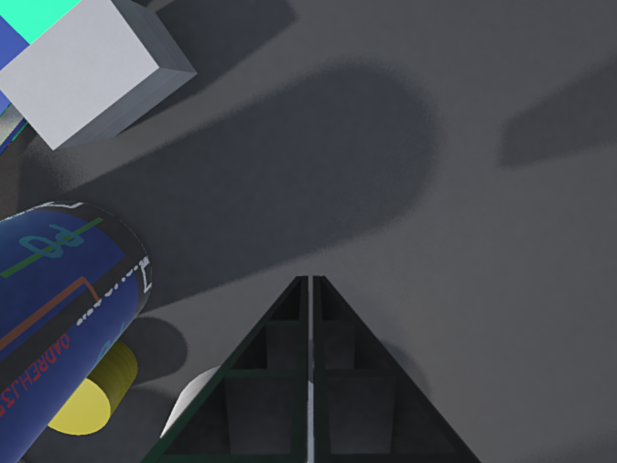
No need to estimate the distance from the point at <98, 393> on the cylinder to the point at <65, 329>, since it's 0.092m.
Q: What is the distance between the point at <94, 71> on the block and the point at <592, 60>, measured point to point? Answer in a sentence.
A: I get 0.231m.
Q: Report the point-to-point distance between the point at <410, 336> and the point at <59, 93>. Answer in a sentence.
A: It comes to 0.227m.
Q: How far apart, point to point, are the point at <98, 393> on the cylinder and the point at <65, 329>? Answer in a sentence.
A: It's 0.092m.
